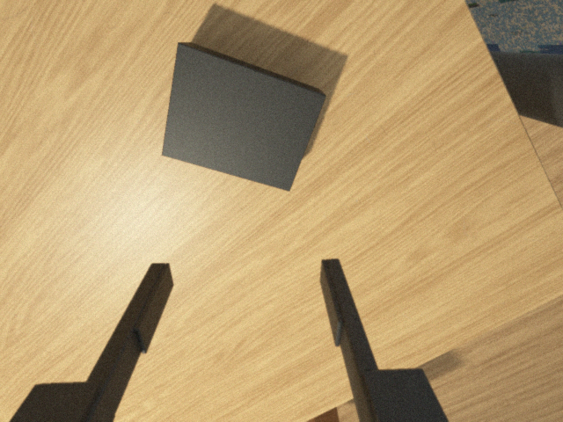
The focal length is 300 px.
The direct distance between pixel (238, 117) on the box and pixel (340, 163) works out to 5 in.
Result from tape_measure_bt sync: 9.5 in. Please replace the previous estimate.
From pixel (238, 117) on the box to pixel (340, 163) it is 9.5 in.
